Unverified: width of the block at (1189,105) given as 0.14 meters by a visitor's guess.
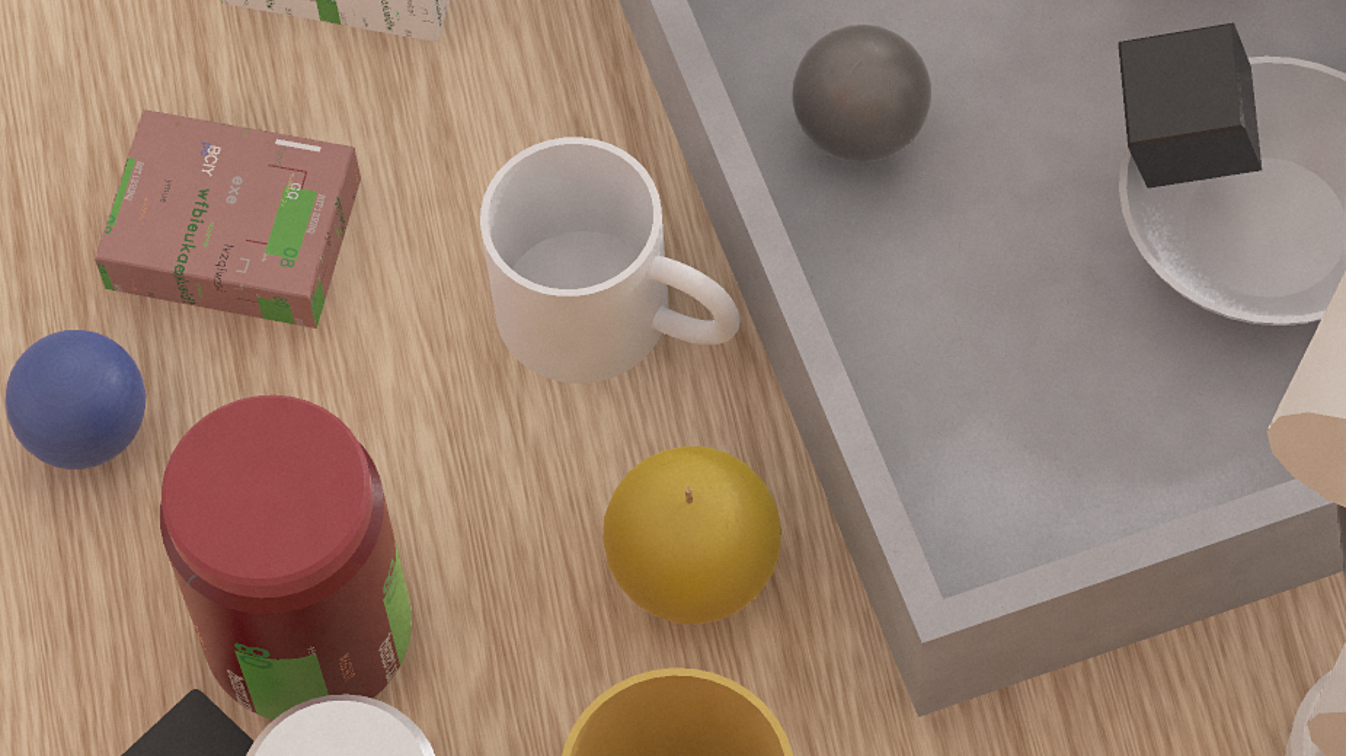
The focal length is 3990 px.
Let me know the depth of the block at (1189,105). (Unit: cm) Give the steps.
Real size: about 5.0 cm
Endpoints: (1124, 115), (1252, 95)
Size in the image = sqrt((1252 - 1124)^2 + (115 - 95)^2) = 130 px
Depth = focal length * real size / size in the image = 3990 * 5.0 / 130 = 153.5 cm
